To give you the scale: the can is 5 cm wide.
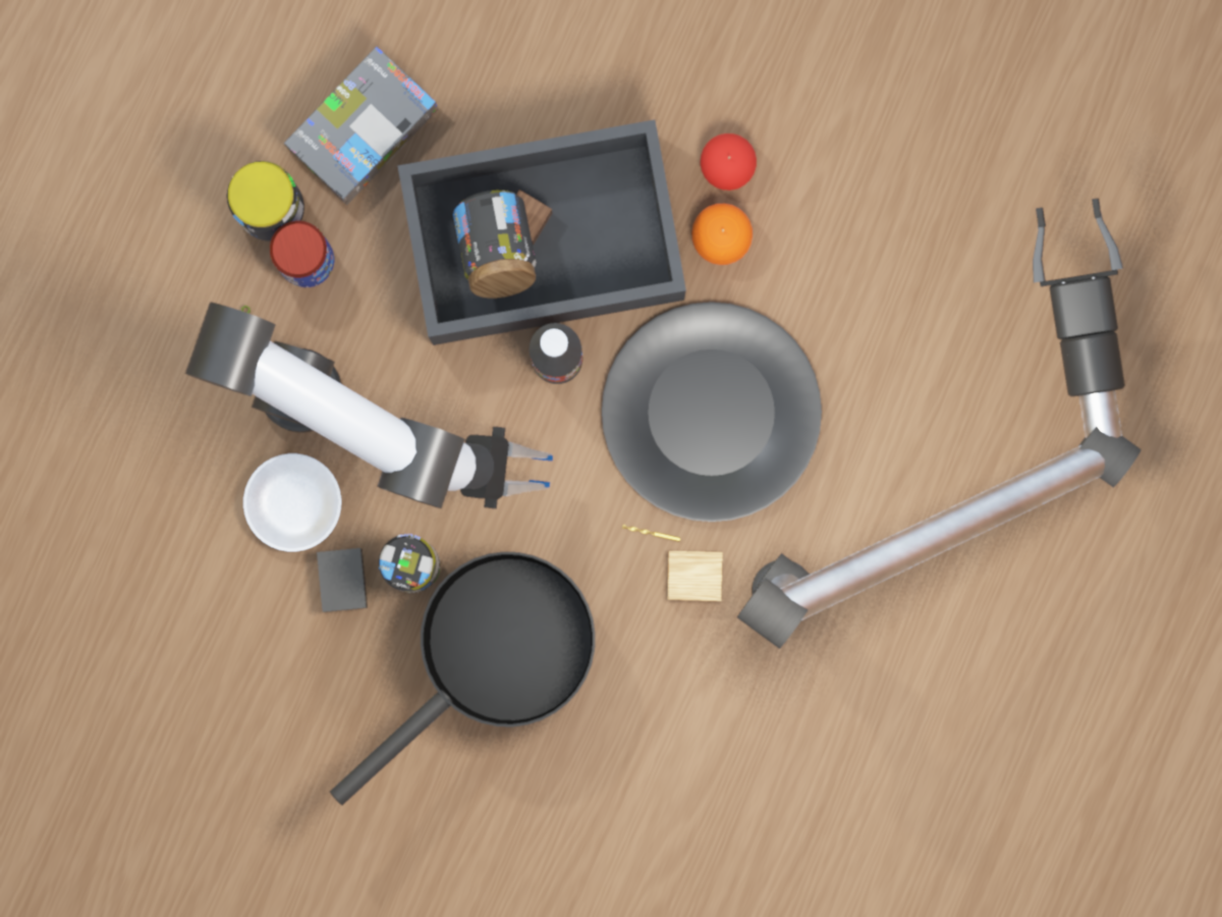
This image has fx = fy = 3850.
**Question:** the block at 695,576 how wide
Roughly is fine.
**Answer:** Approximately 5 cm.

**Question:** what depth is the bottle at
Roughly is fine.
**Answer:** Approximately 328 cm.

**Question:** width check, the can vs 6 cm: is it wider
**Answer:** No.

